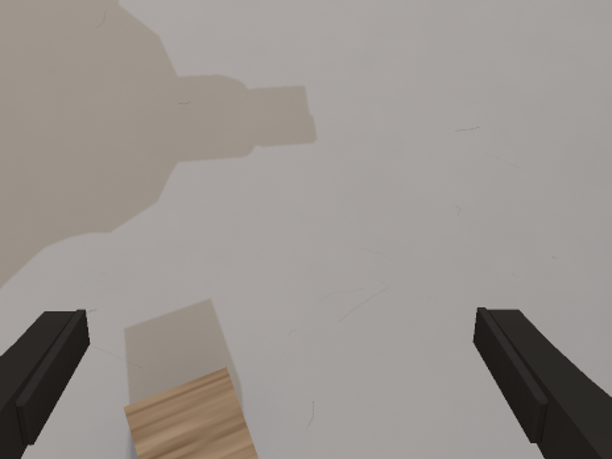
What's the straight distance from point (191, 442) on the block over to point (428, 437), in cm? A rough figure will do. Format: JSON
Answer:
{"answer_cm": 11}
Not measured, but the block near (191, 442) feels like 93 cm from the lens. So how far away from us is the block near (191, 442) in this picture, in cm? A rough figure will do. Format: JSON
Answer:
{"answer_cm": 19}
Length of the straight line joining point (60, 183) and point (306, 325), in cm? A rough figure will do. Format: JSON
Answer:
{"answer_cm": 12}
